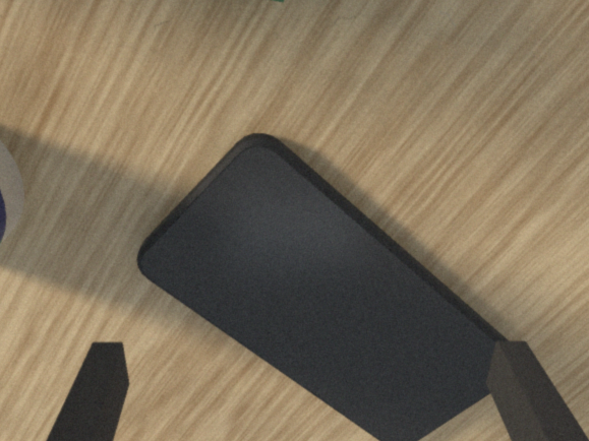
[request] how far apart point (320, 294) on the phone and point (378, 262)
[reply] Approximately 2.4 cm.
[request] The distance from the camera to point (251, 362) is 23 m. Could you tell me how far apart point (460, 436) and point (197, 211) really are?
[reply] It comes to 15.5 cm.
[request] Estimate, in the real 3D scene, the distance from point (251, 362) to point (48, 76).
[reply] Roughly 12.9 cm.
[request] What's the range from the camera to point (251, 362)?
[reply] I think there's been a mix-up: it looks like 23.4 cm, not 23 m.
